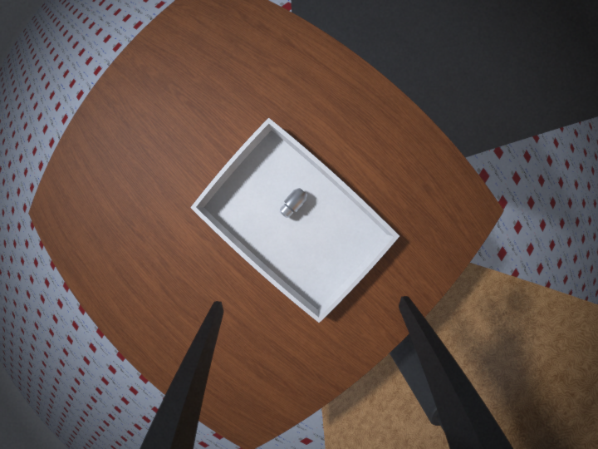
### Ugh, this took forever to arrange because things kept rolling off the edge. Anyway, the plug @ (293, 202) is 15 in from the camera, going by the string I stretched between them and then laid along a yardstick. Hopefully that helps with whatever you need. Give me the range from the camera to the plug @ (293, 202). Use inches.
15 in

